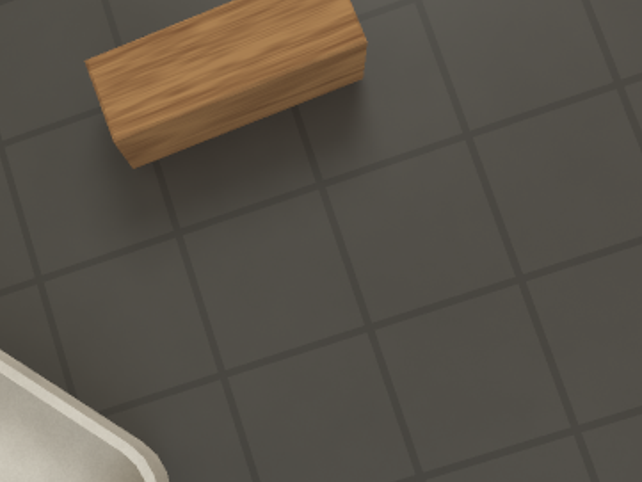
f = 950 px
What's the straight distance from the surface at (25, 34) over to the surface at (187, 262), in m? 0.097
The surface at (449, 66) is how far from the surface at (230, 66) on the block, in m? 0.075
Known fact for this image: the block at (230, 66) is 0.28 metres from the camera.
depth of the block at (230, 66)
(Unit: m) 0.28
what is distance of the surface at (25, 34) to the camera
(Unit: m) 0.315
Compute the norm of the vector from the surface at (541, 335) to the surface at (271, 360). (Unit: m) 0.081
